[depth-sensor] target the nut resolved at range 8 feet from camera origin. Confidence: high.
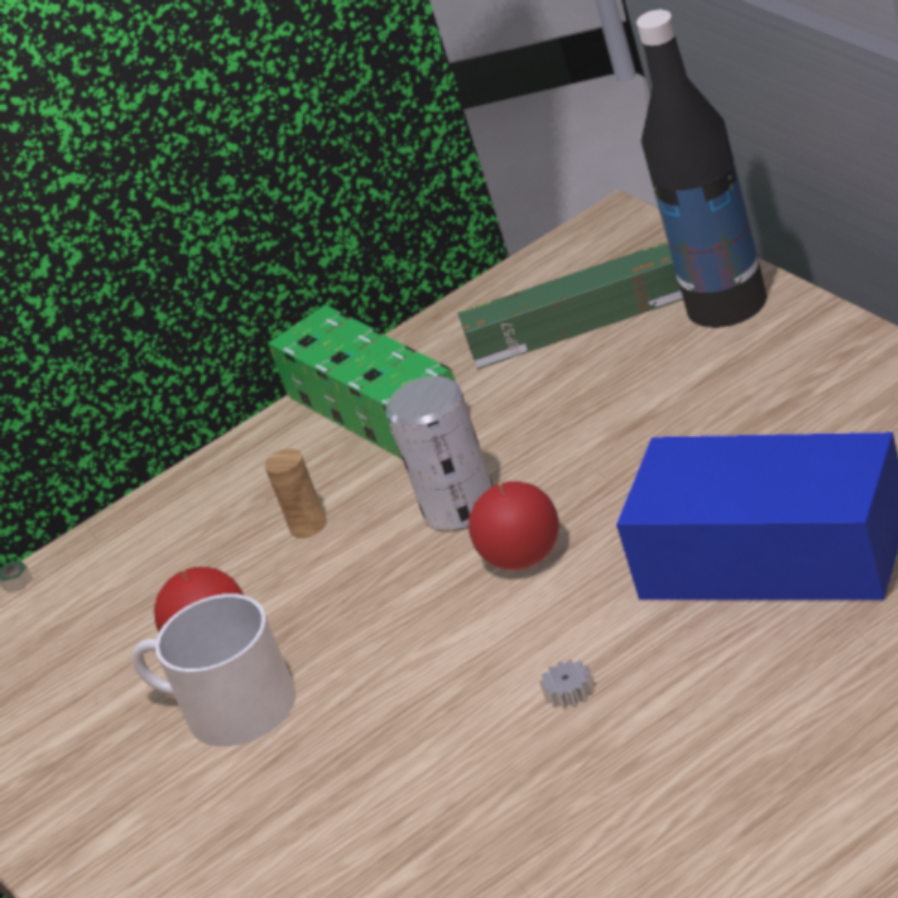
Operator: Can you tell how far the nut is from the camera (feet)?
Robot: 8
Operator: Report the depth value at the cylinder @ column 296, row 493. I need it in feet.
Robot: 8
